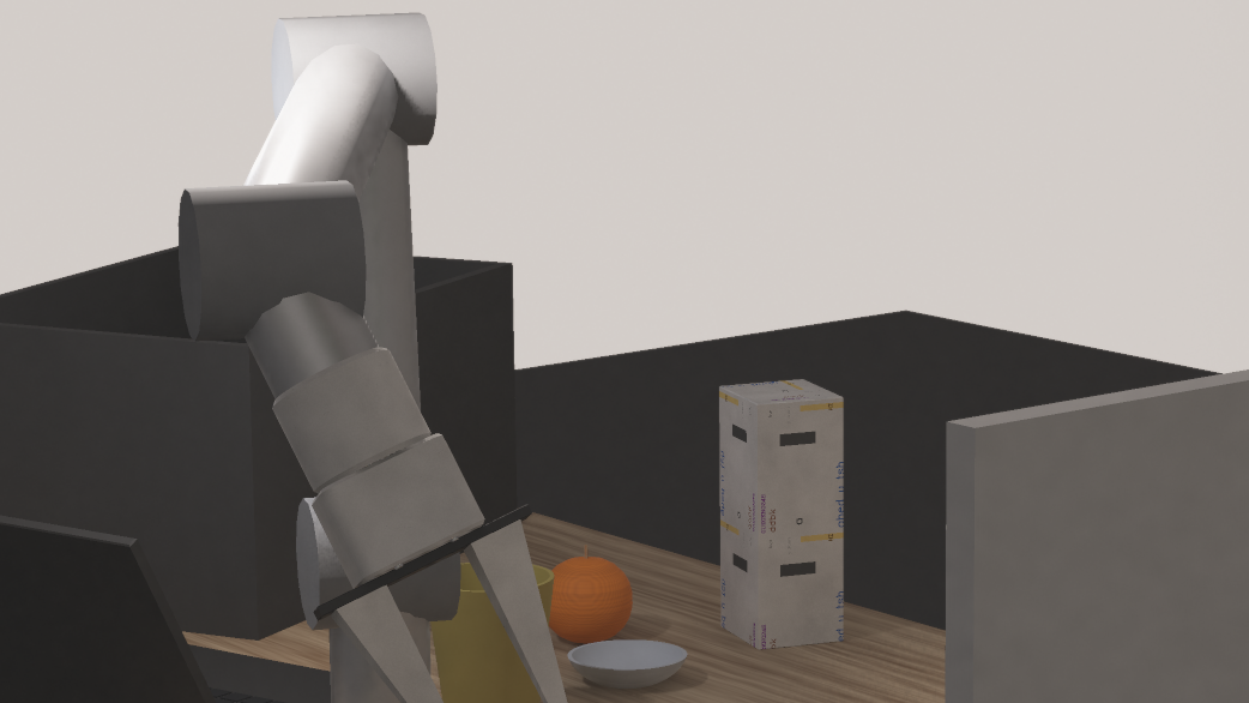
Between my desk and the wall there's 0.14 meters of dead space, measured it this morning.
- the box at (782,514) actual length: 0.19 meters
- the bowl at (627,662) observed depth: 3.06 meters
